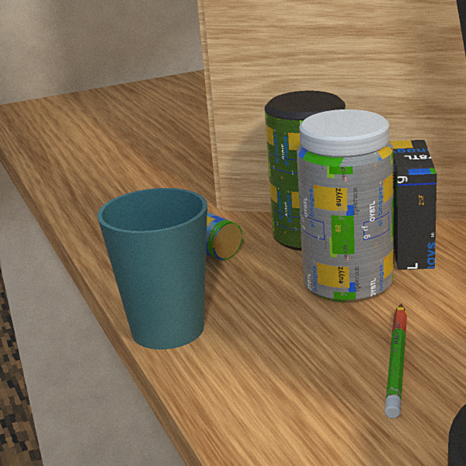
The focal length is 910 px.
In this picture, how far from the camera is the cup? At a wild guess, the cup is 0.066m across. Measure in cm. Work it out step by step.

Physical size ≈ 6.2 cm
Edges: (113, 268), (205, 268)
Size in the image = 205 − 113 = 92 px
Depth = focal length × physical size / size in the image = 910 × 6.2 / 92 = 61.3 cm
